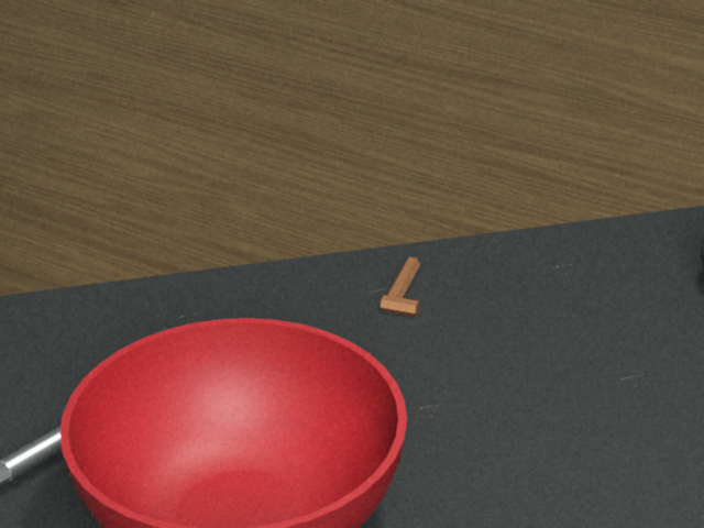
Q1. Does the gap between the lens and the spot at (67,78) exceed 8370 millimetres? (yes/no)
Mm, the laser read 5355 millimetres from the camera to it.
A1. No

